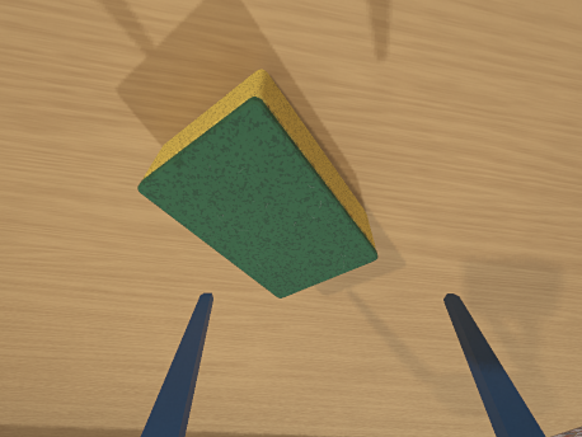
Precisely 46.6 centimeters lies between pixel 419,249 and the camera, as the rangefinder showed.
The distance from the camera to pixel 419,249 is 46.6 centimeters.
